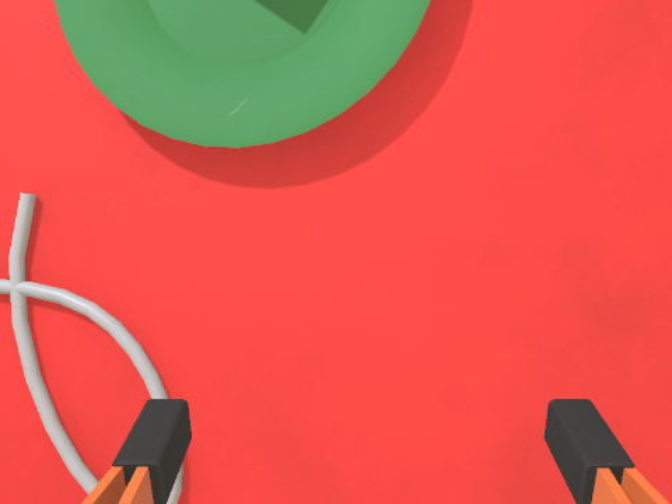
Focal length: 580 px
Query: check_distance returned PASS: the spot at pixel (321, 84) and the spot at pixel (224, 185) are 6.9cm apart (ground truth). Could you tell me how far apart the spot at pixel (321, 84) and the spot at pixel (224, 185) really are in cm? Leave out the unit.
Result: 6.9
